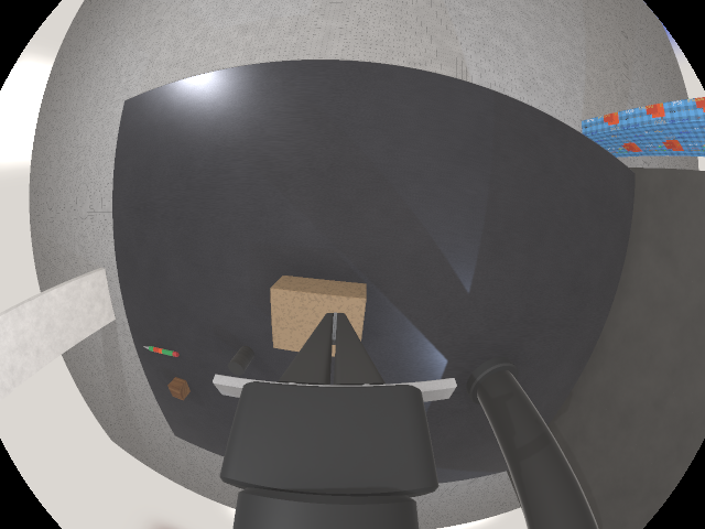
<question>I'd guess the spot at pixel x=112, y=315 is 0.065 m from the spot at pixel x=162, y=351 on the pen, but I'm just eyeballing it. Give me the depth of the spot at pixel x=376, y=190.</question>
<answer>The depth is 0.264 m.</answer>
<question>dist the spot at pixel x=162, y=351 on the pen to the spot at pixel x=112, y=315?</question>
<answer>1.775 m or so.</answer>
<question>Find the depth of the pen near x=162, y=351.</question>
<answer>Looks like 0.338 m.</answer>
